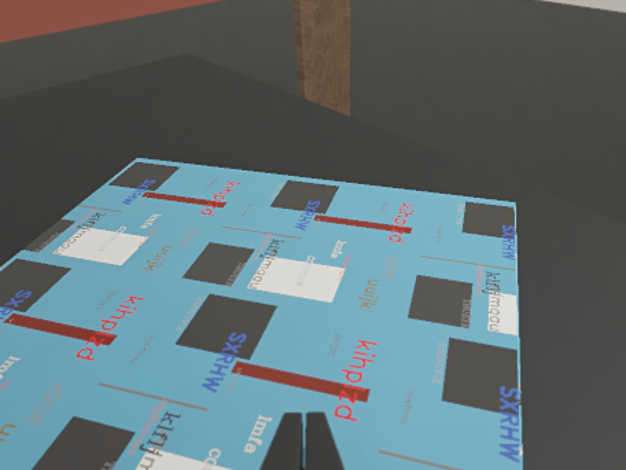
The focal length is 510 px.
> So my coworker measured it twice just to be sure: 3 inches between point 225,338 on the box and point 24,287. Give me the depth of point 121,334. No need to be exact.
That's 6 inches.
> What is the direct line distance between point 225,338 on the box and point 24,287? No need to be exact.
3 inches, going by the figure you gave.
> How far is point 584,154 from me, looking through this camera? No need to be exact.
That's 72 inches.
